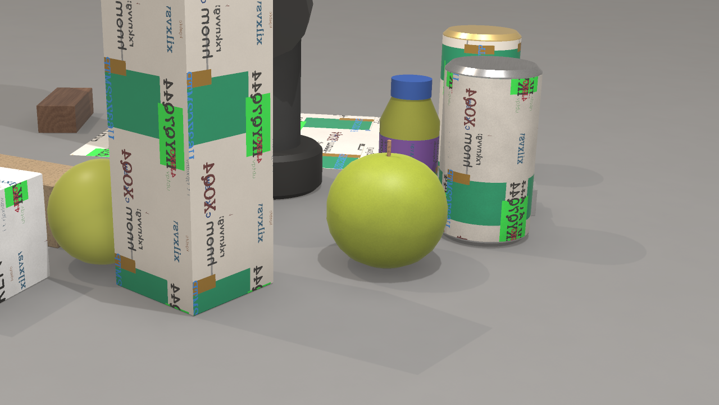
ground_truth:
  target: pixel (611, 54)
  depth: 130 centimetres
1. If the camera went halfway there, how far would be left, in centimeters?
65
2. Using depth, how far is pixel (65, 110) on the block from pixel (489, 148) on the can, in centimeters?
41.1
